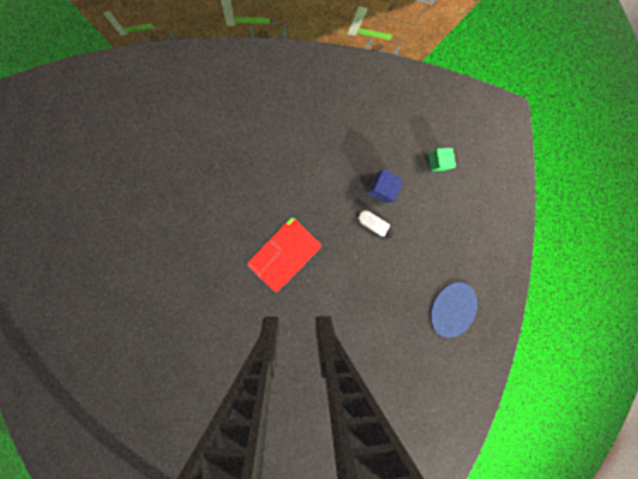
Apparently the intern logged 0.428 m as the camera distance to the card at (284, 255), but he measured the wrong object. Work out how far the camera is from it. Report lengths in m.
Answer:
Depth: 0.382 m.
